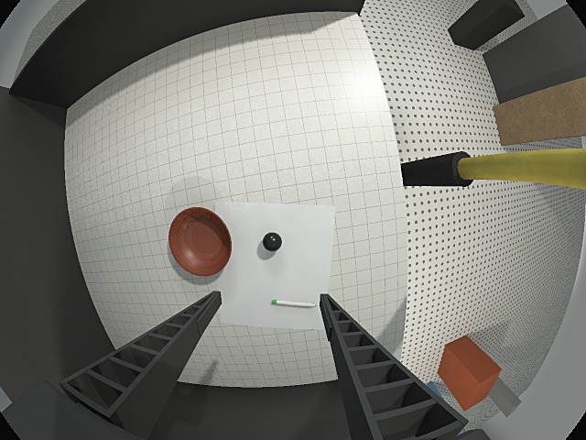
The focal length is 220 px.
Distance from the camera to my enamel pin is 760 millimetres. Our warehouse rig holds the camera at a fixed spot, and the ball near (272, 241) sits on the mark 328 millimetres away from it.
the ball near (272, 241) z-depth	328 millimetres
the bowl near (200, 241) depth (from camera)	357 millimetres
